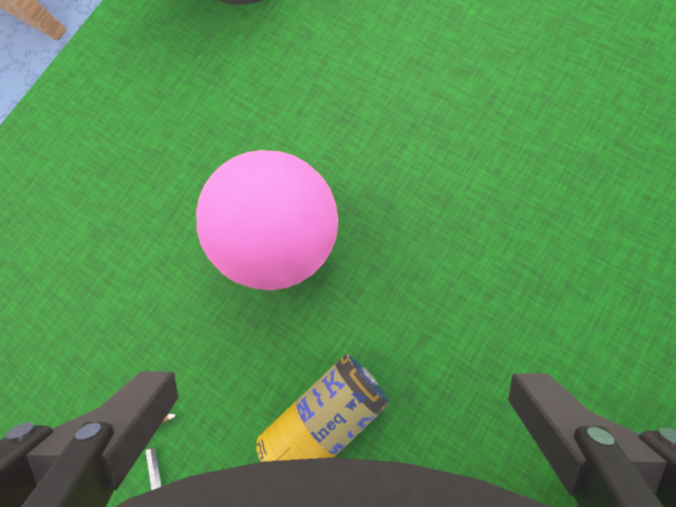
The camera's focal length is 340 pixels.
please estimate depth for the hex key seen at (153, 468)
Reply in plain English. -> Roughly 15 cm.
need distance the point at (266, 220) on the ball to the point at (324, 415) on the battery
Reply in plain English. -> roughly 7.6 cm
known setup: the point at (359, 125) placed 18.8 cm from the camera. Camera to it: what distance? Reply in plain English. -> The depth is 18.8 cm.
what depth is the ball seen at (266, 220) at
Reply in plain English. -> It's 12 cm away.
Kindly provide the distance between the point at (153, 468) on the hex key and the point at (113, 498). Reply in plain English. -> Straight line: 2.6 cm.
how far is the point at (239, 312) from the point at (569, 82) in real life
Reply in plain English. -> It comes to 21.3 cm.
